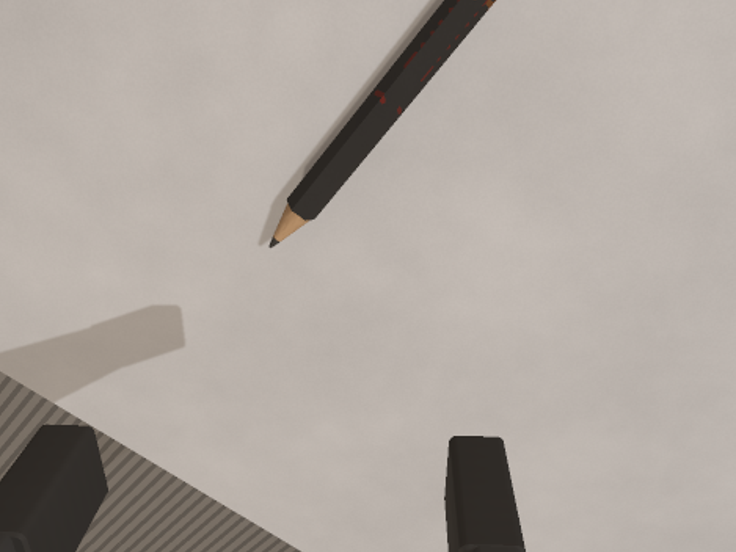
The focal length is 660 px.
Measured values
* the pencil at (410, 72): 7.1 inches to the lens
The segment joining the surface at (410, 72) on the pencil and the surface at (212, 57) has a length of 2.3 inches.
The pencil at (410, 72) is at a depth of 7.1 inches.
